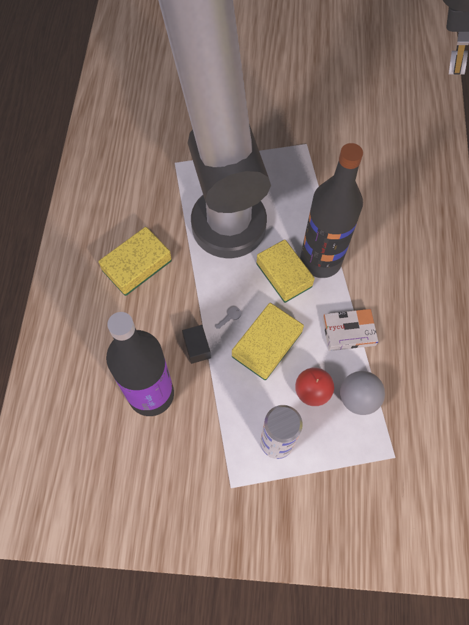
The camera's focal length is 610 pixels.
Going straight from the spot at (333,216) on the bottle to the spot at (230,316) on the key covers 26 cm.
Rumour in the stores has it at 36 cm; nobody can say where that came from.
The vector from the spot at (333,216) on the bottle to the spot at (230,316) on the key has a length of 26 cm.
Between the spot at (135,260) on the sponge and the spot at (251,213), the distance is 22 cm.
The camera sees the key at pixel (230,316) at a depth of 104 cm.
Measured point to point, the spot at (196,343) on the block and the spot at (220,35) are 48 cm apart.
